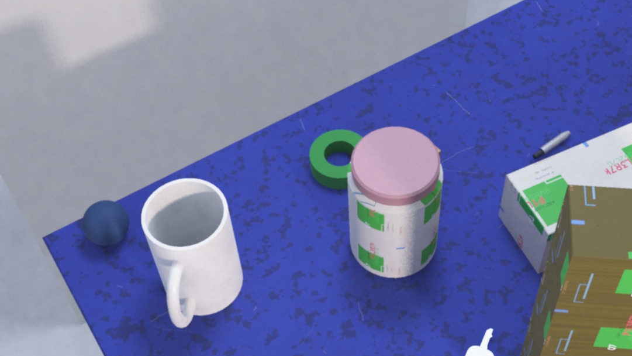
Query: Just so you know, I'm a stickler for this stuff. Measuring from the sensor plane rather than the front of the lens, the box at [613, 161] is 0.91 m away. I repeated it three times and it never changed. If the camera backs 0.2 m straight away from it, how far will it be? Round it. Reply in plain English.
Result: It works out to 1.11 m.
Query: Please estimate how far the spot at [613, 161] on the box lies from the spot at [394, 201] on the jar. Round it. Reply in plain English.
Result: The straight-line distance between the spot at [613, 161] on the box and the spot at [394, 201] on the jar is 0.24 m.
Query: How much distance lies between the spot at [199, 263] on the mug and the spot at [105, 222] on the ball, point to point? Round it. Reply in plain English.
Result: As the crow flies, the spot at [199, 263] on the mug to the spot at [105, 222] on the ball is 0.14 m.
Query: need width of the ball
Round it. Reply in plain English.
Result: In reality, the ball is 0.04 m wide.
